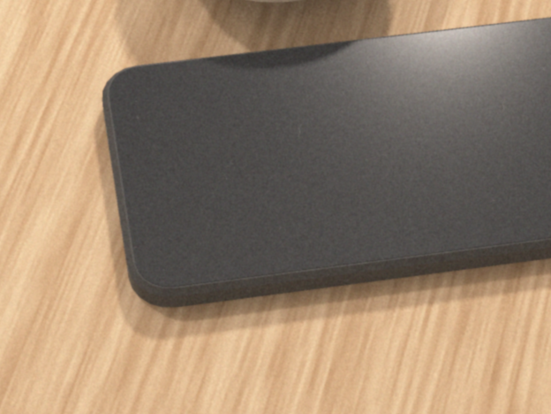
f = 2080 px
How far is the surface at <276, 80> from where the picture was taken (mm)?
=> about 565 millimetres
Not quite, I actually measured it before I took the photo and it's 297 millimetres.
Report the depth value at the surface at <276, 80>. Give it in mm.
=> 297 millimetres
